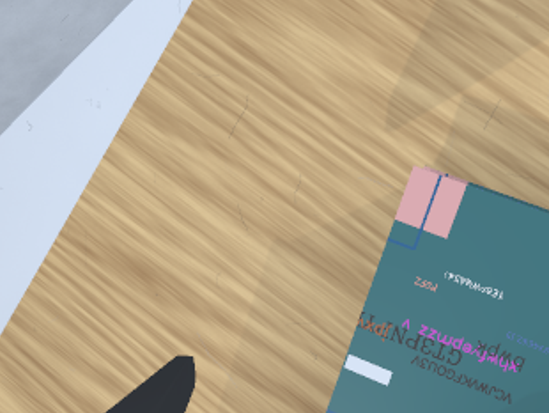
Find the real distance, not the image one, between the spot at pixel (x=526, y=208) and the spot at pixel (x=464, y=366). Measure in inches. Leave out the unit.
1.5
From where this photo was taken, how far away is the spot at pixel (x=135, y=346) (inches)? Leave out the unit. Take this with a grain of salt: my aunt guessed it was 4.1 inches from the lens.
7
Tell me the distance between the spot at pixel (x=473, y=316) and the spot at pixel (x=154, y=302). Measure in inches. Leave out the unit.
3.9
